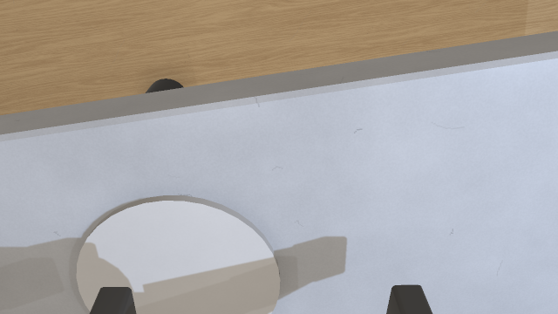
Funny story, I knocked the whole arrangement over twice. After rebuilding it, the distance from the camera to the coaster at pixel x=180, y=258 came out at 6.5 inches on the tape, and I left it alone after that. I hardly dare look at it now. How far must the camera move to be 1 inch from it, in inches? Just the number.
5.5
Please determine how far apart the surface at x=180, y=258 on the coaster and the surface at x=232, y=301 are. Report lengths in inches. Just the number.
1.1
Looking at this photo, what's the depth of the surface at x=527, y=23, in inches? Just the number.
32.8
